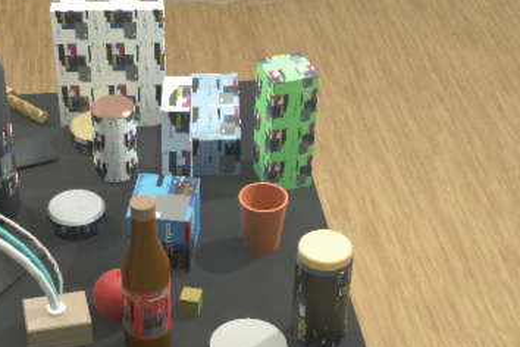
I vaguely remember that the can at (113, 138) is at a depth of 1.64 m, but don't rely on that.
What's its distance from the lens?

Its depth is about 1.69 m.

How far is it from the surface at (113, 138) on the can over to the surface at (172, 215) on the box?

Straight line: 0.21 m.

